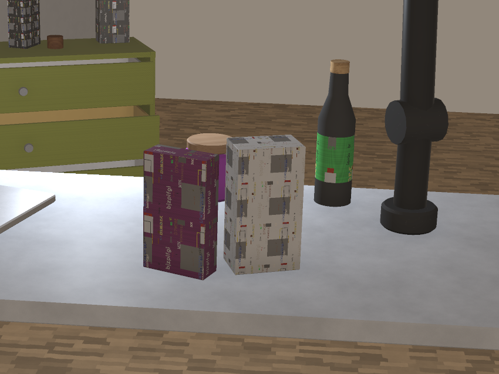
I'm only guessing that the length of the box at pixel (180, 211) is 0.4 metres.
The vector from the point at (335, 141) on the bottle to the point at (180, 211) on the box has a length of 0.37 metres.
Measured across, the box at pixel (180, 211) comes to 0.1 metres.
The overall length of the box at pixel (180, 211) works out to 0.17 metres.
